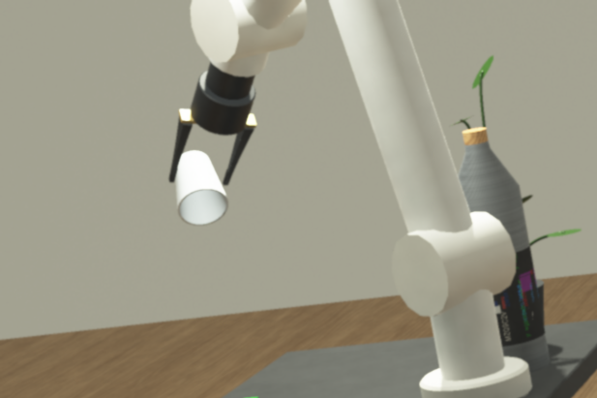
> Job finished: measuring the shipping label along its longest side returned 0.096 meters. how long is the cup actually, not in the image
0.1 meters
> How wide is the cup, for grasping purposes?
0.06 meters
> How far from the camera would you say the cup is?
2.96 meters
